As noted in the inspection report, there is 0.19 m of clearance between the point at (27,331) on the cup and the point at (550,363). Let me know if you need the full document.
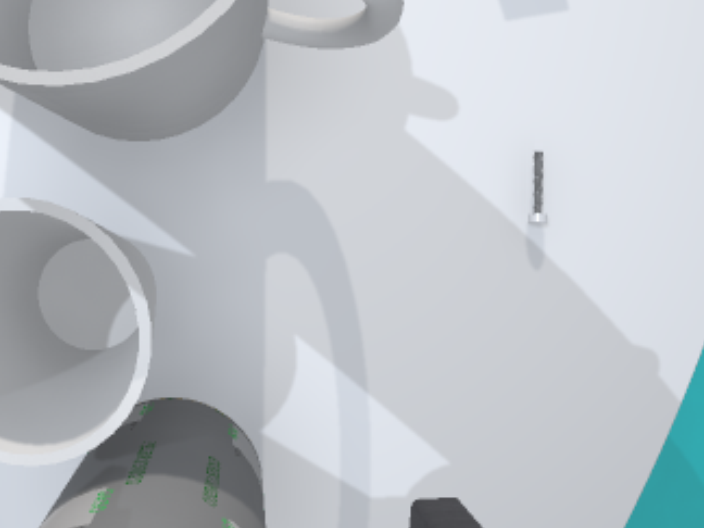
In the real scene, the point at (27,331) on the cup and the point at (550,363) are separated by 0.19 m, point to point.
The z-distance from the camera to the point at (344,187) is 0.25 m.
